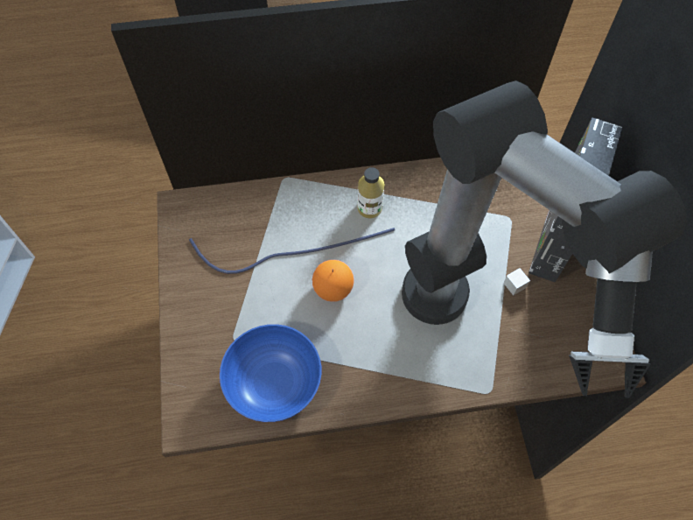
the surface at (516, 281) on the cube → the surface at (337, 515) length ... 1.07m
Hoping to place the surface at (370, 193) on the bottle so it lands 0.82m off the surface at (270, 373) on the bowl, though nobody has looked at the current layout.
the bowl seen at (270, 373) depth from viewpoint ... 1.29m
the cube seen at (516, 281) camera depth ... 1.35m
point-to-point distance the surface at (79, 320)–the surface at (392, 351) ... 1.44m
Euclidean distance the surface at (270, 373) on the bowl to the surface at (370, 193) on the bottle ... 0.41m
